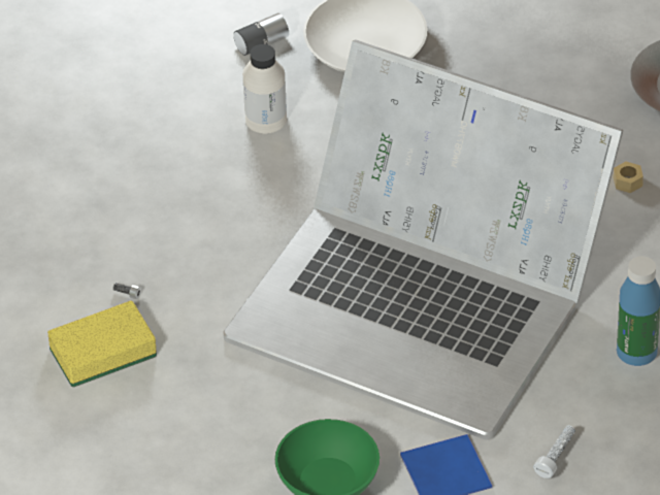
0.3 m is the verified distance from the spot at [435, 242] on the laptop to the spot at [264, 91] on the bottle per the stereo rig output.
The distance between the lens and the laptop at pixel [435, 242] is 3.9 m.
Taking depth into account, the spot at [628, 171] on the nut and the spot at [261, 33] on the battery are 0.5 m apart.
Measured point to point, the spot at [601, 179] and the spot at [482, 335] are 0.2 m apart.
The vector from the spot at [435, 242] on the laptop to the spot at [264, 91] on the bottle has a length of 0.3 m.
